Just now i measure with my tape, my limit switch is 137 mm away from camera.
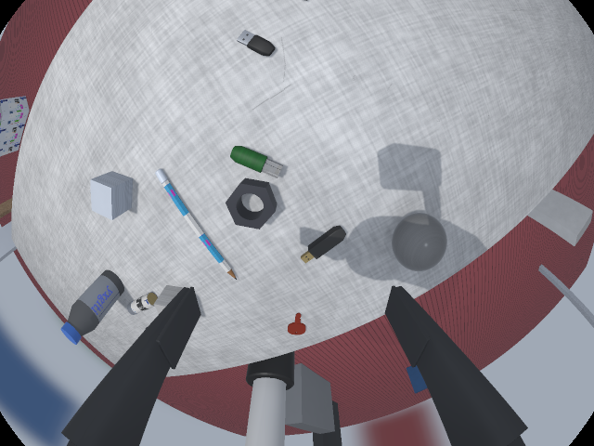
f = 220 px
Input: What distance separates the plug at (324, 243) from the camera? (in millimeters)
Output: 208 mm.
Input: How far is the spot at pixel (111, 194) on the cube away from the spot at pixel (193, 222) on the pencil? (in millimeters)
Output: 94 mm.
